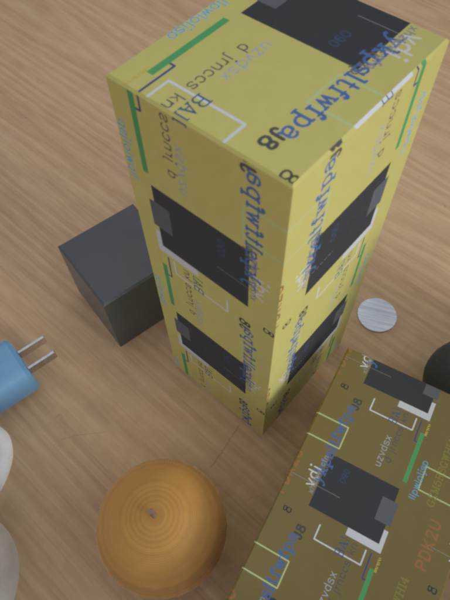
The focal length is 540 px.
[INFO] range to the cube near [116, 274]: 303 mm
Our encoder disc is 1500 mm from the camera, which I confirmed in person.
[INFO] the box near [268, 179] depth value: 137 mm
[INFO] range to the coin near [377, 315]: 342 mm
